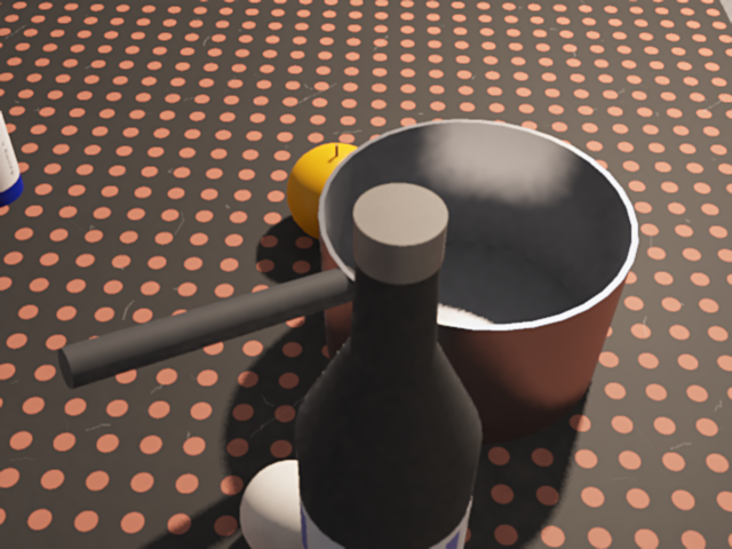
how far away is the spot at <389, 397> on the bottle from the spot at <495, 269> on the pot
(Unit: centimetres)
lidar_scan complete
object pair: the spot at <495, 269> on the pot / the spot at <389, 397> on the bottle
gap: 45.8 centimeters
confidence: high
45.8 centimeters
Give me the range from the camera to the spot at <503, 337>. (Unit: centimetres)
60.5 centimeters
